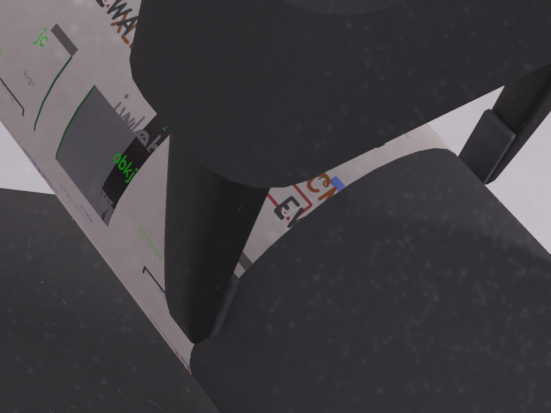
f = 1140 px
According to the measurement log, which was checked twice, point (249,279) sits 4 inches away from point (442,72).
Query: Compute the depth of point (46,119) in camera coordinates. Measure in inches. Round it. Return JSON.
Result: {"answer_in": 13}
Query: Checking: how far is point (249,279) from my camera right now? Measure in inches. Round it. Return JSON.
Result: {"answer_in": 12}
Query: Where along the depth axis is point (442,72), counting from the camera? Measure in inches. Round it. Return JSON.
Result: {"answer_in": 8}
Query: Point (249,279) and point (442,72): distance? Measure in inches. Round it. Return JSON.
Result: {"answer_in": 4}
